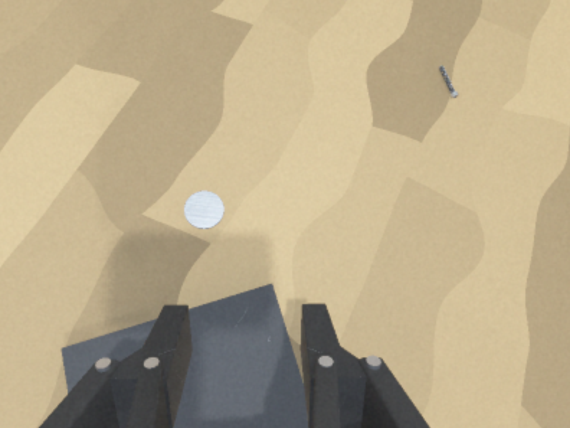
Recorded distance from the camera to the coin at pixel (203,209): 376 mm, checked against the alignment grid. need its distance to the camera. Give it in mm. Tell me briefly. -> It's 376 mm, as stated.
